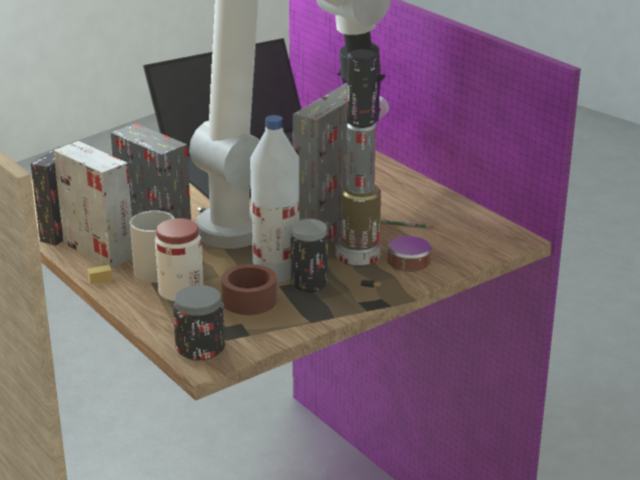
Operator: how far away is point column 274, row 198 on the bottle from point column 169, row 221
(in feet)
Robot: approx 0.6 feet
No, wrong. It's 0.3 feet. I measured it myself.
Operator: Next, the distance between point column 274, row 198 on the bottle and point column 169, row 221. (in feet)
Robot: It's 0.3 feet, as stated.
